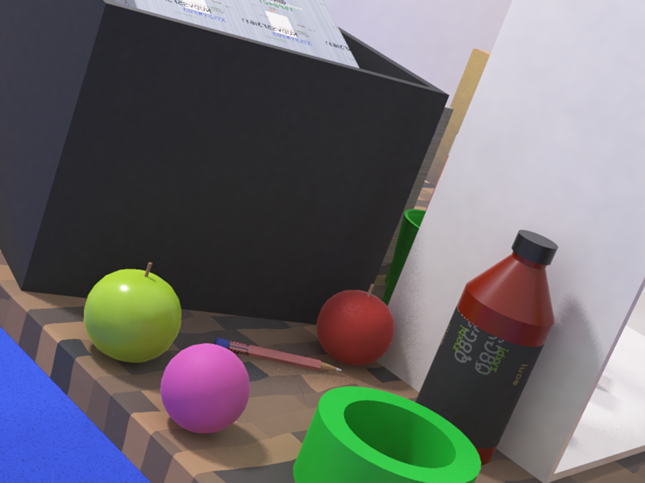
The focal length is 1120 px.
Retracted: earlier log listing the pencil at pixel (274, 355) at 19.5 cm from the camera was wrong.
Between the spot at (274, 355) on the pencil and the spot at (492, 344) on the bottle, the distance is 17.3 cm.
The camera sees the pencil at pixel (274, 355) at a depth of 85.6 cm.
